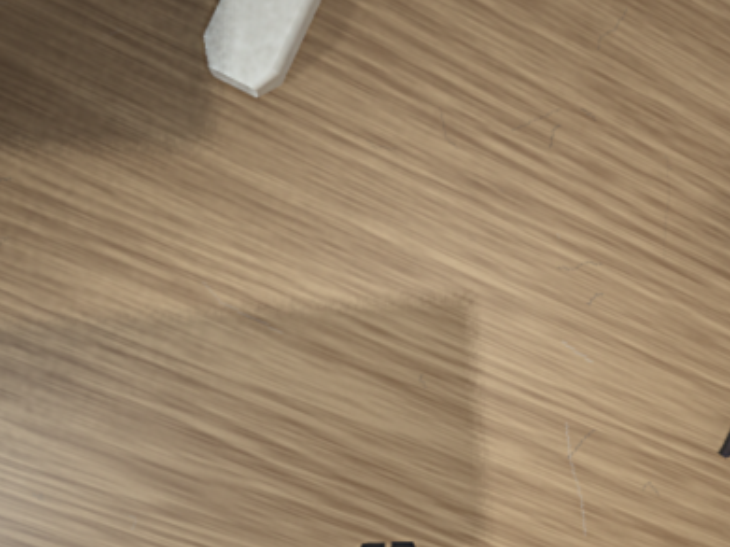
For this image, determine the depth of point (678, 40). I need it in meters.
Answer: 0.2 m or so.
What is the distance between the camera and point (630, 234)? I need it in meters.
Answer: Somewhere near 0.201 m.
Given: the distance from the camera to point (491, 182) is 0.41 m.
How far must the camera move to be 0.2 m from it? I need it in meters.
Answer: Going by the figure you gave, it's 0.21 m.
